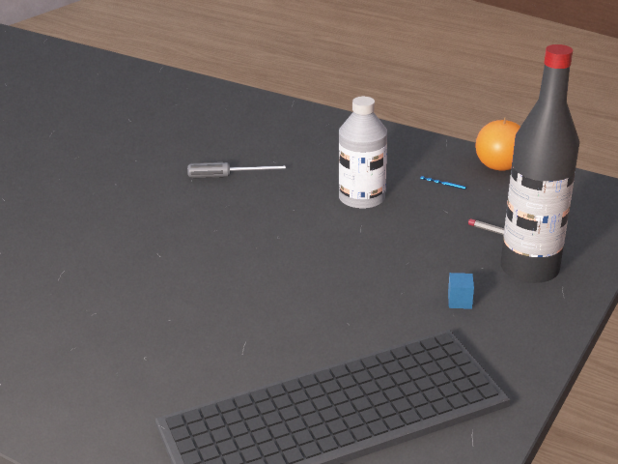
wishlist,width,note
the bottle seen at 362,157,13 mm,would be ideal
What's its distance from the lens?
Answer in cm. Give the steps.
Actual size ≈ 6.6 cm
Endpoints: (339, 152), (386, 152)
Size in pixels = 386 - 339 = 47 px
Focal length ≈ 970 px
Depth = focal length * actual size / size in pixels = 970 * 6.6 / 47 = 136.2 cm
